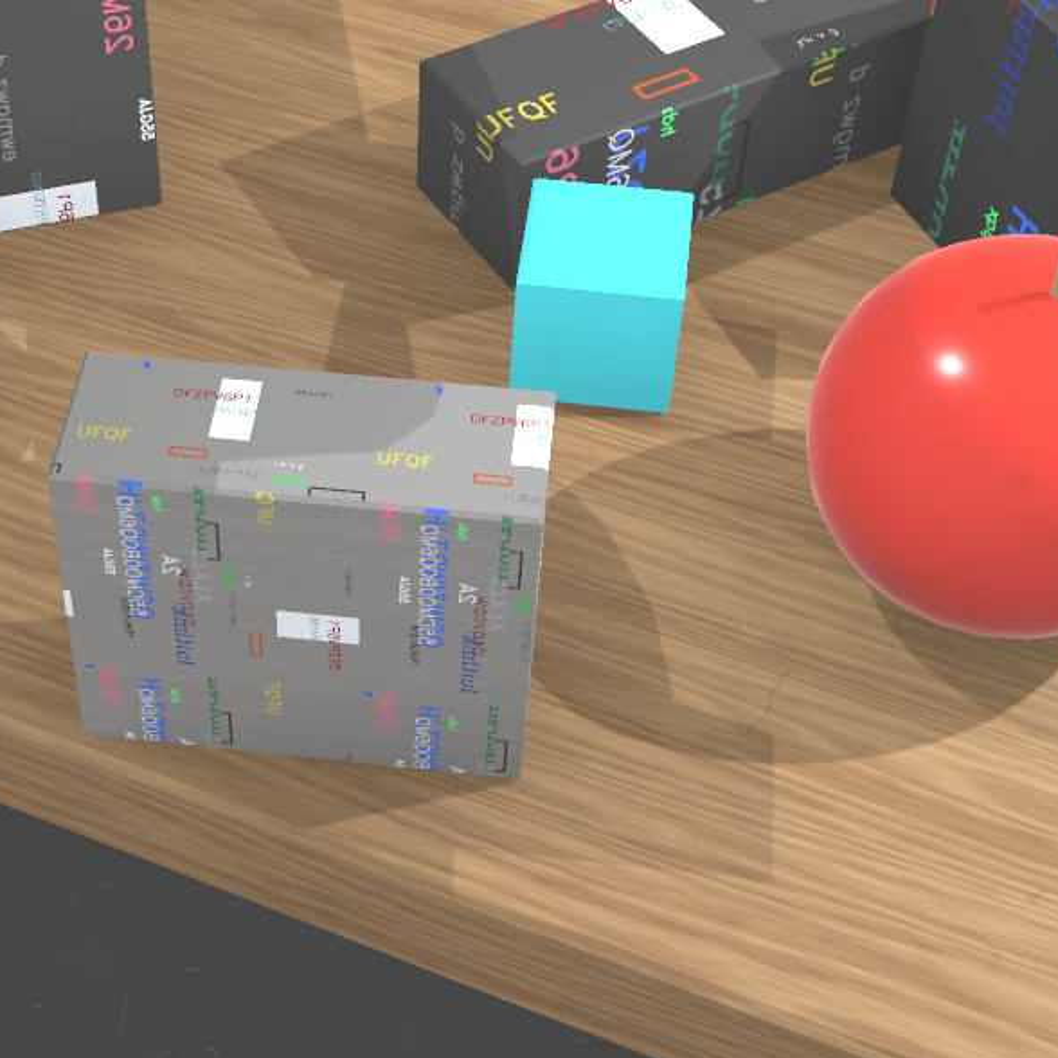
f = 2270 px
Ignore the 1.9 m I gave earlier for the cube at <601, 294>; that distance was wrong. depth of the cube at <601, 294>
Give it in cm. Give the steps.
True size ≈ 3.4 cm
Edges: (518, 286), (682, 303)
Apparent size = √((682 − 518)² + (303 − 286)²) = 165 px
Depth = focal length × true size / apparent size = 2270 × 3.4 / 165 = 46.8 cm
